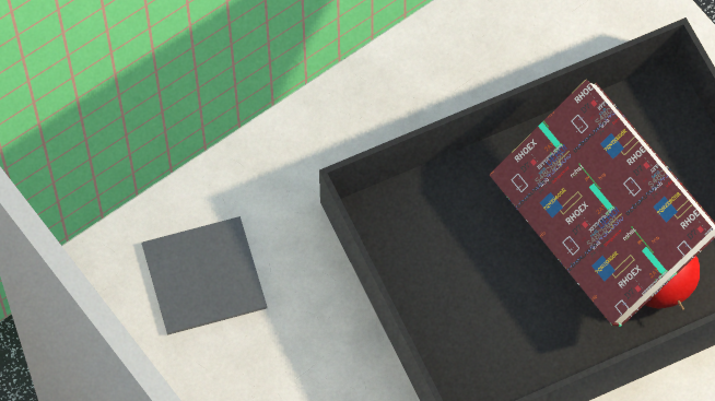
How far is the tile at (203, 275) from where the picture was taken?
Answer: 2.72 meters.
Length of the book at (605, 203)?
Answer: 0.2 meters.
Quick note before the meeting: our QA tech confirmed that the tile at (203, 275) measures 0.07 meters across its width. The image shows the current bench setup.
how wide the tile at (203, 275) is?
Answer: 0.07 meters.
